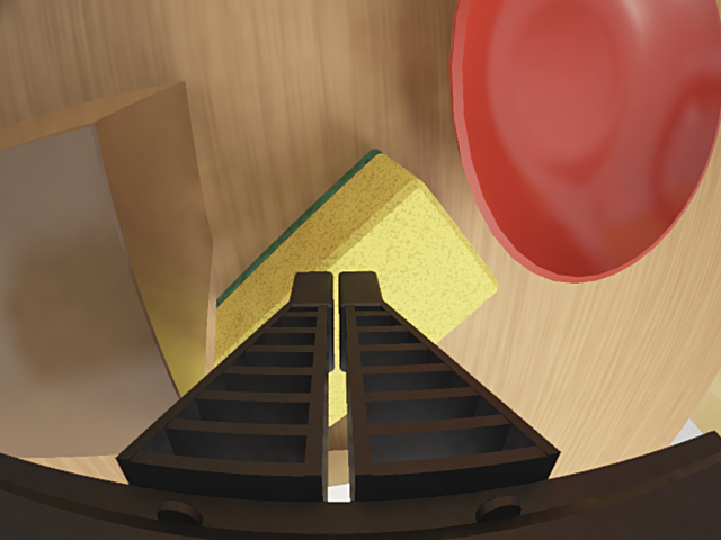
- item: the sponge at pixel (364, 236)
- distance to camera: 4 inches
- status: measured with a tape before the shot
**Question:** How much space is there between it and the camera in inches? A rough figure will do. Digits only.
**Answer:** 4

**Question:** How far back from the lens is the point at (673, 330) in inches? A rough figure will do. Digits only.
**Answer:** 10

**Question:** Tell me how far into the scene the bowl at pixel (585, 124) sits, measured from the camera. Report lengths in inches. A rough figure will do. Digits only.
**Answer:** 6

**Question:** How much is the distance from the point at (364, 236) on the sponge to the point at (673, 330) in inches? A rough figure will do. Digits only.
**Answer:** 12

